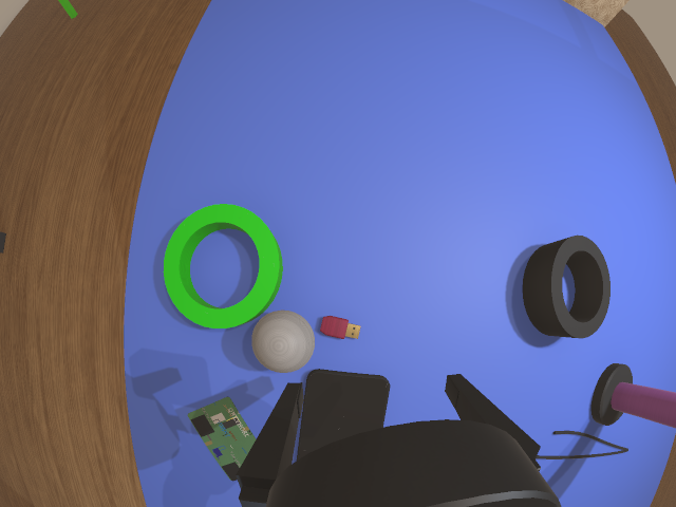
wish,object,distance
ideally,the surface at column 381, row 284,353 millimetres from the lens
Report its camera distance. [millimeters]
270 millimetres
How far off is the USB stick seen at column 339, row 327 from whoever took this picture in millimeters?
254 millimetres
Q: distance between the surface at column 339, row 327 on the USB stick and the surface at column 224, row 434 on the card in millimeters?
159 millimetres
